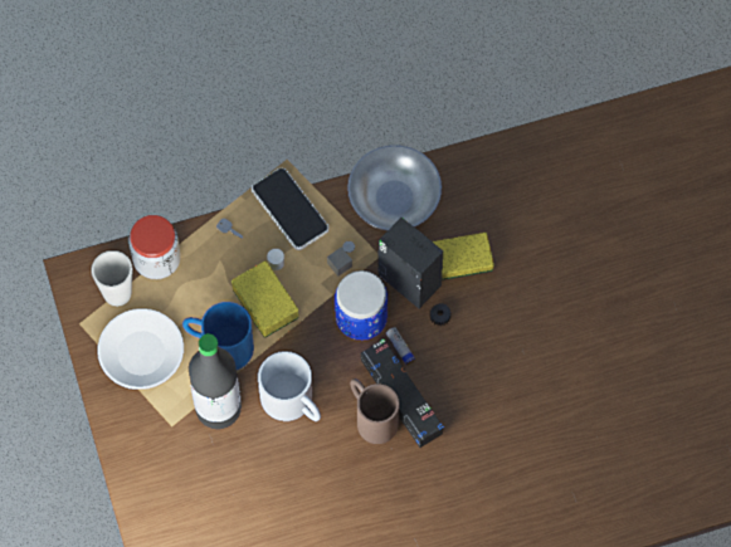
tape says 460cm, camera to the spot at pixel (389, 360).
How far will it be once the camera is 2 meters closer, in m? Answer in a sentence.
That would be 2.6 meters.
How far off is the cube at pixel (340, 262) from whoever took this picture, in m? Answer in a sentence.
The camera is 4.68 meters from the cube at pixel (340, 262).
